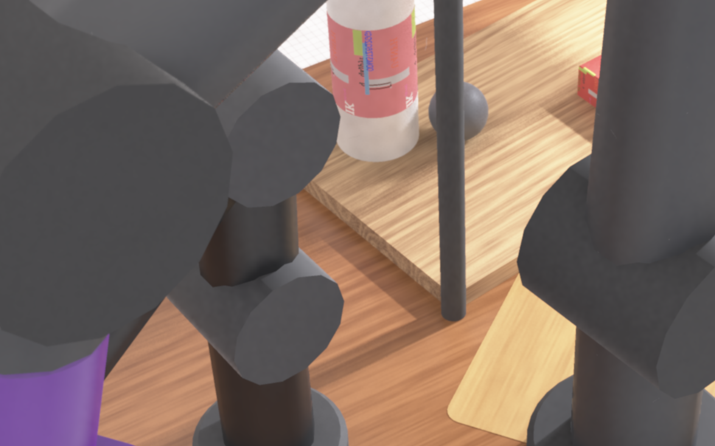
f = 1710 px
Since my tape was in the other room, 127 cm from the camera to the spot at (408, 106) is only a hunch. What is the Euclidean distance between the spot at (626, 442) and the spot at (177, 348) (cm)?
31.6 cm
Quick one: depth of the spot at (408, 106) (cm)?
119 cm
